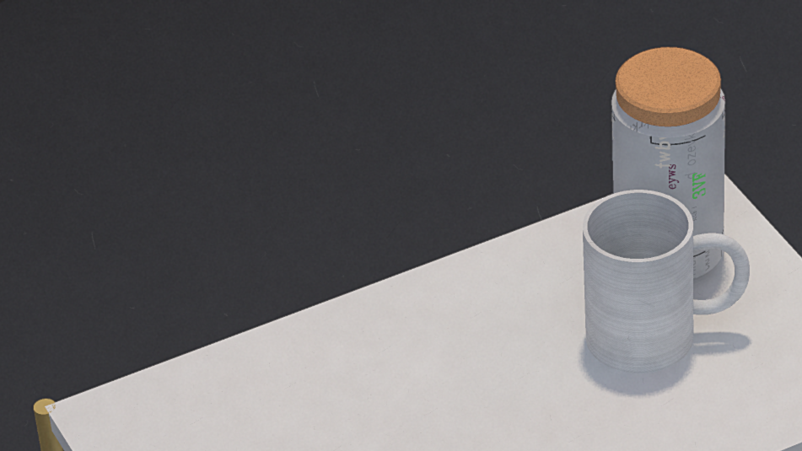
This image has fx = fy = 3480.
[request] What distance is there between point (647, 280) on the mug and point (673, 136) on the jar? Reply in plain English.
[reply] ~0.1 m
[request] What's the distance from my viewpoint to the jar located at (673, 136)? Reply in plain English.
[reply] Somewhere near 2.2 m.
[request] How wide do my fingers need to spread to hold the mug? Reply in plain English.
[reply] I'd say 0.1 m.
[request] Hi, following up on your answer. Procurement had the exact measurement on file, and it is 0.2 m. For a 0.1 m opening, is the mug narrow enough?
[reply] no
